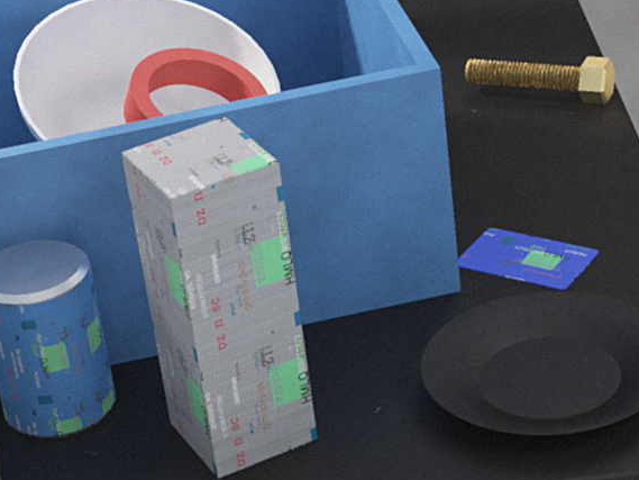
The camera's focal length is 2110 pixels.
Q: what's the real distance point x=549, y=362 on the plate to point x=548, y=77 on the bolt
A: 0.37 m
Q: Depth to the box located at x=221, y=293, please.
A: 1.24 m
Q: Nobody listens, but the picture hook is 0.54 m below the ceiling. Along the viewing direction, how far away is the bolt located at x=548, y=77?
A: 1.66 m
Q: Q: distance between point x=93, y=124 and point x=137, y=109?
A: 0.1 m
